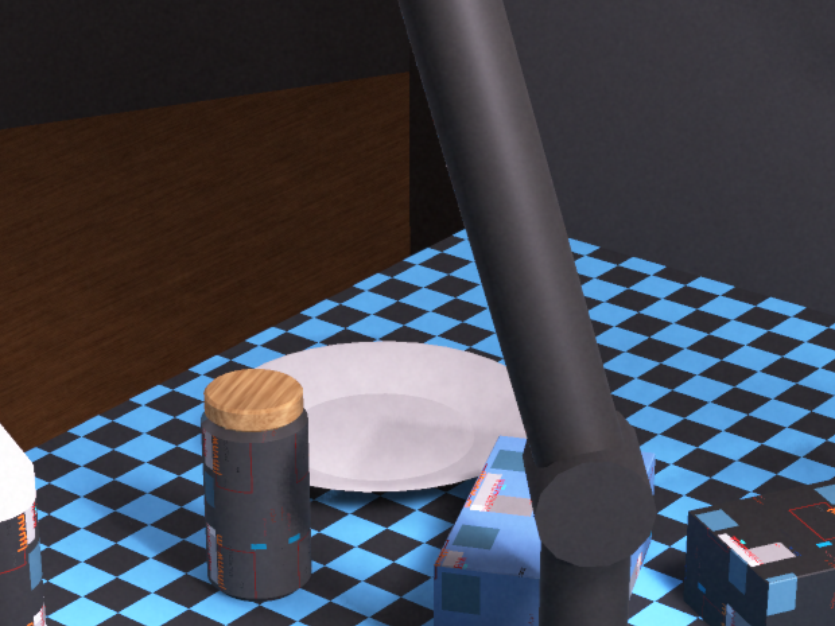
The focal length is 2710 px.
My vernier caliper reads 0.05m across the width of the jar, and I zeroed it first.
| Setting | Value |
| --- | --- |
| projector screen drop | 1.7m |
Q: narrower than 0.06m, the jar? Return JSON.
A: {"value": true}
